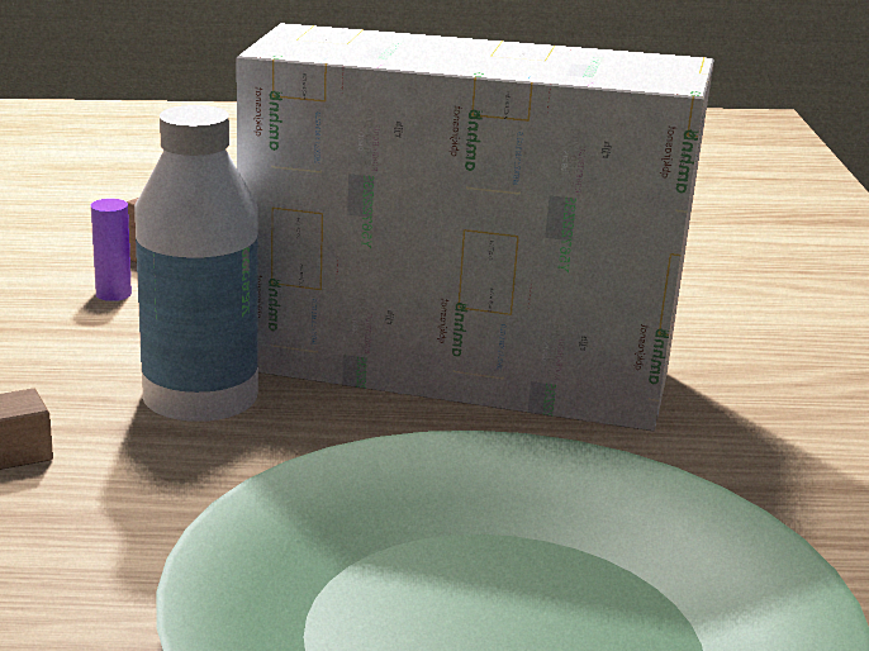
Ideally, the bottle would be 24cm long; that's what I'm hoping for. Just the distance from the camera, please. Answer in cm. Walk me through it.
True size ~ 14.1 cm
Edge pixels: (195, 105), (195, 421)
Size in pixels = 421 - 105 = 316 px
Focal length ~ 1510 px
Depth = focal length * true size / size in pixels = 1510 * 14.1 / 316 = 67.4 cm
